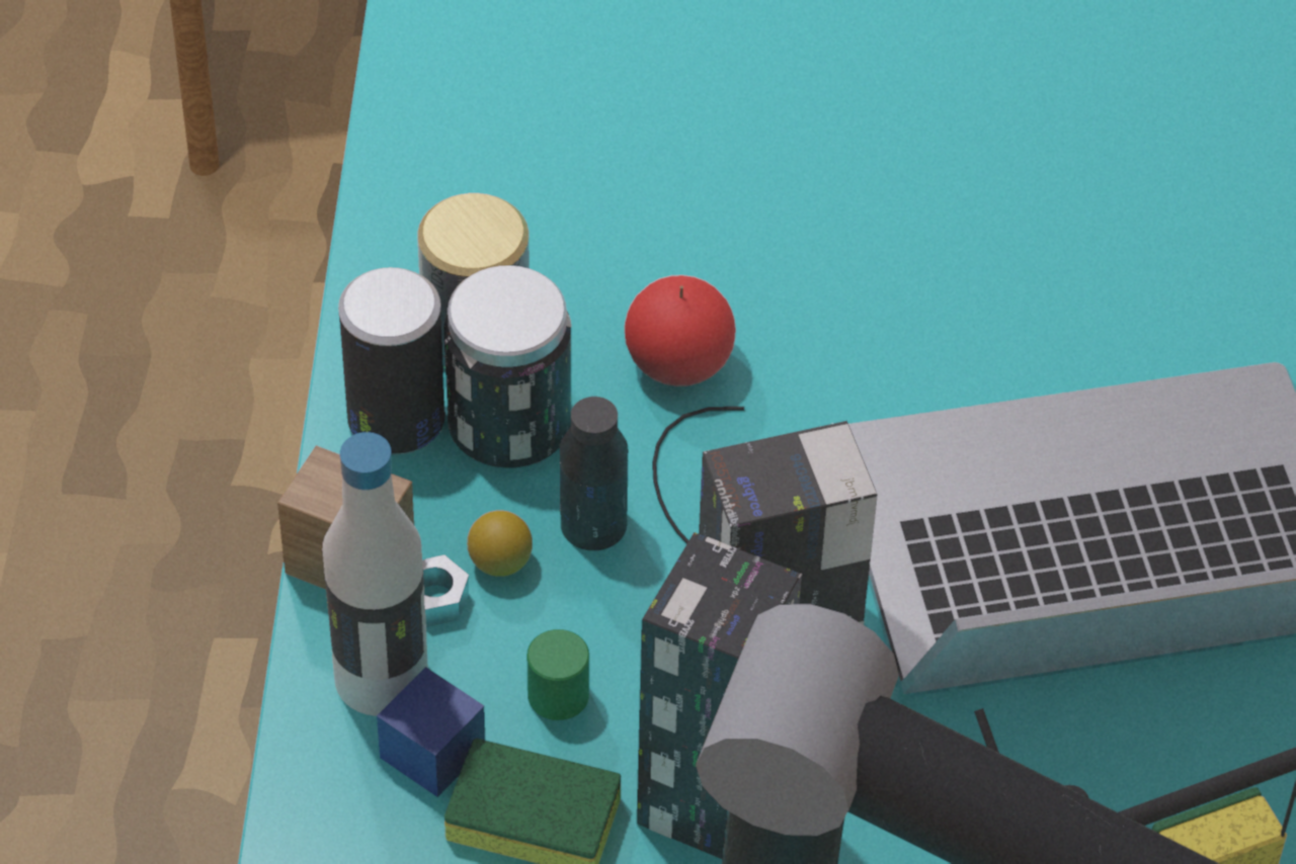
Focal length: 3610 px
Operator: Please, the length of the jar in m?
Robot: about 0.14 m
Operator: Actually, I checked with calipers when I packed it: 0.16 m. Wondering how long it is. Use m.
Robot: 0.16 m
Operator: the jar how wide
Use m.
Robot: about 0.1 m
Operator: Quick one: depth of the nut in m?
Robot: about 2.72 m
